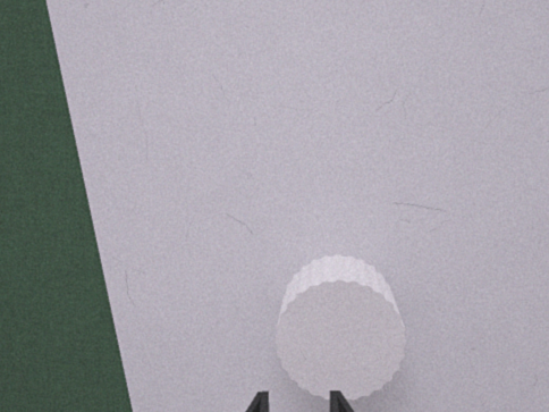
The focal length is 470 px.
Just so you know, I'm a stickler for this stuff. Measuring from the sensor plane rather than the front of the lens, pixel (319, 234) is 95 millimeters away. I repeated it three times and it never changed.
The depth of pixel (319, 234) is 95 millimeters.
